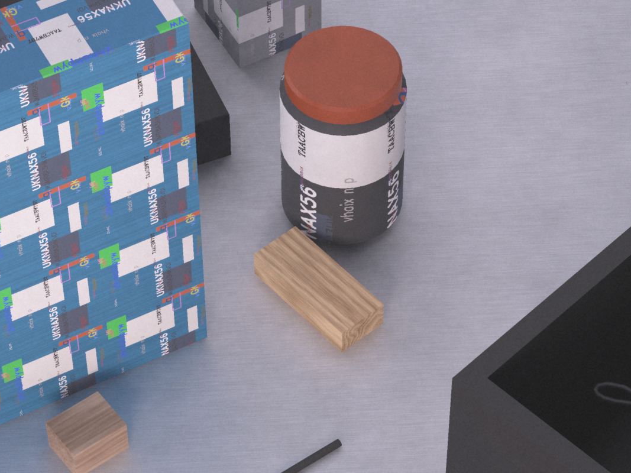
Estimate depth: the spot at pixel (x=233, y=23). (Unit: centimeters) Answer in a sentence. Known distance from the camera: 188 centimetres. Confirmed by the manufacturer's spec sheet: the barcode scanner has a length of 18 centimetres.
The answer is 188 centimetres.
